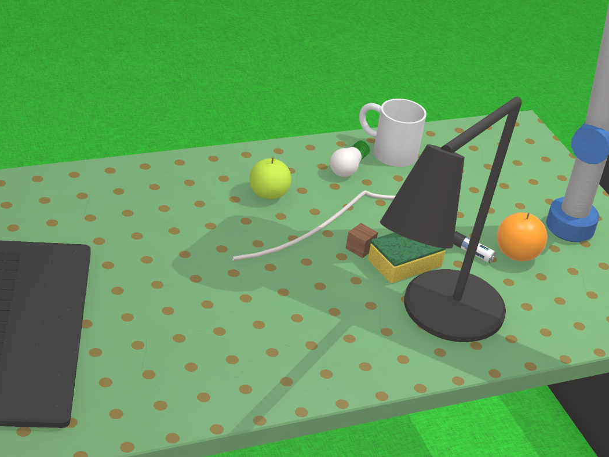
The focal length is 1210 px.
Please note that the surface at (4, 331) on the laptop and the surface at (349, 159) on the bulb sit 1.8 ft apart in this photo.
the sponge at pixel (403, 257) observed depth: 5 ft
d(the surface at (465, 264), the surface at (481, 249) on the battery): 0.4 ft
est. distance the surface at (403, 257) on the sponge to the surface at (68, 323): 1.4 ft
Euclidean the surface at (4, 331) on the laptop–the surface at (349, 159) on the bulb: 1.8 ft
